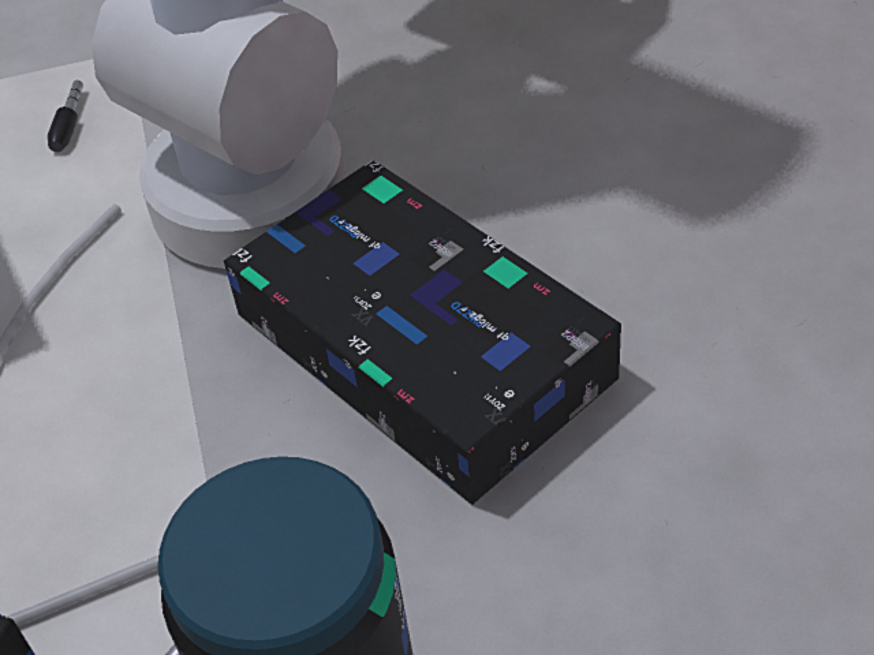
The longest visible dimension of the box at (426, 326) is 172 millimeters.
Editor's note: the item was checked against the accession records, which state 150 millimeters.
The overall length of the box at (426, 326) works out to 150 millimeters.
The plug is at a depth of 668 millimeters.
